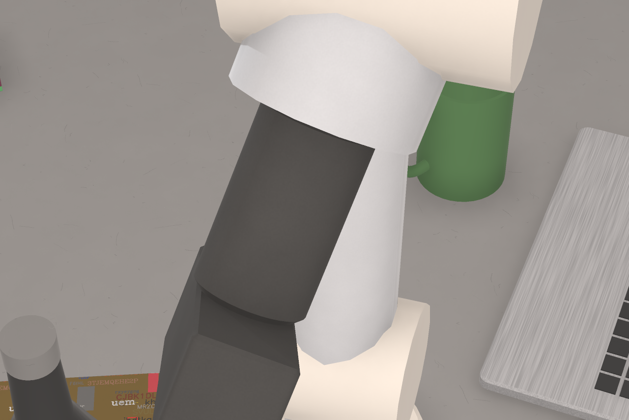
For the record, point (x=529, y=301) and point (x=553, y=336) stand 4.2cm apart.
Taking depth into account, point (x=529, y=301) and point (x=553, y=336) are 4.2cm apart.
